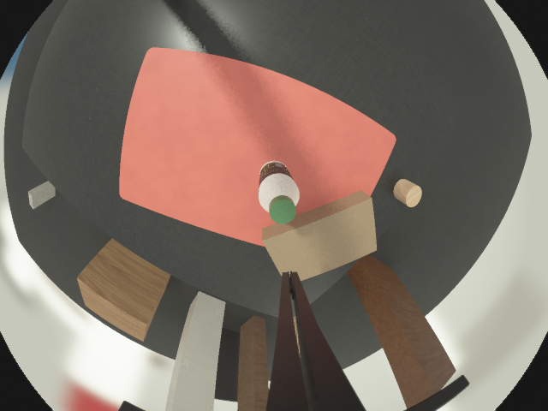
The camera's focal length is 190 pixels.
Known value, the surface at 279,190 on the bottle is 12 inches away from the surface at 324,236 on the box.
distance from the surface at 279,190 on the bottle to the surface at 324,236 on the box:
12 inches
